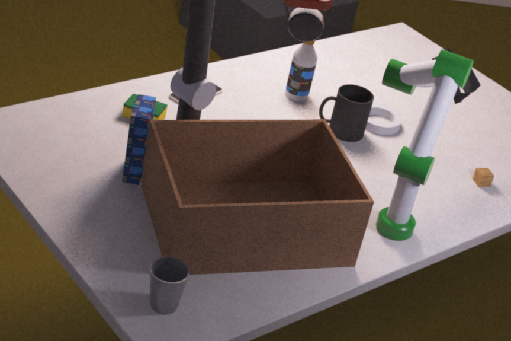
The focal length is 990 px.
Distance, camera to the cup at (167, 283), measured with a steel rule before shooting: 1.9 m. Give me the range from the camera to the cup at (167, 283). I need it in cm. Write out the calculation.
Distance = 190.0 cm (given)
So the depth is 190.0 cm.
